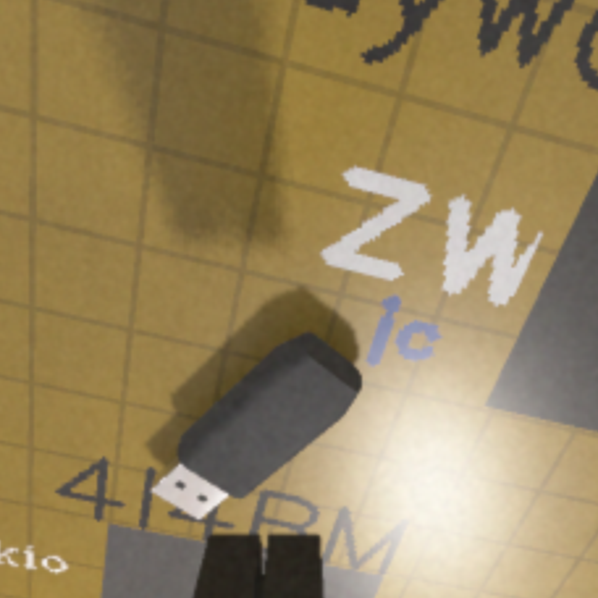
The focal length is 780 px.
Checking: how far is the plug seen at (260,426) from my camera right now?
5.4 inches
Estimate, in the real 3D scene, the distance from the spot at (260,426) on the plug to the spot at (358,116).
2.2 inches
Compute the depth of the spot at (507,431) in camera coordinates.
5.7 inches
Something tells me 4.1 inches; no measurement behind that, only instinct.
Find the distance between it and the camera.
5.7 inches
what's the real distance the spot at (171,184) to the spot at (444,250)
1.7 inches
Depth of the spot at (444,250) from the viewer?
5 inches
